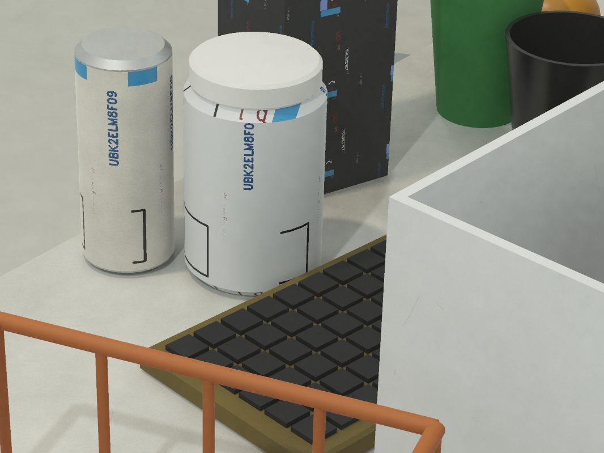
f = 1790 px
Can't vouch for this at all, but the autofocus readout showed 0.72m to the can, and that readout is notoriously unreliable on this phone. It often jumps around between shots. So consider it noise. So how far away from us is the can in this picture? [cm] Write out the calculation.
True span ≈ 14.0 cm
Edges: (123, 26), (125, 274)
Span in pixels = √((125 - 123)² + (274 - 26)²) = 248 px
Distance from the camera = focal length · true span / span in pixels = 1790 · 14.0 / 248 = 101.0 cm
